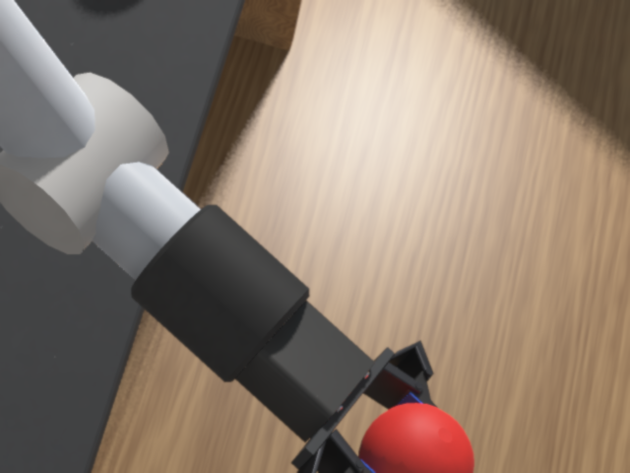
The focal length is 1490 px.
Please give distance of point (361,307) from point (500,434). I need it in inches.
~8.8 inches

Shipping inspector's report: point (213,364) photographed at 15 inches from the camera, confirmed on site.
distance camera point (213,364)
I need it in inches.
It's 15 inches away.

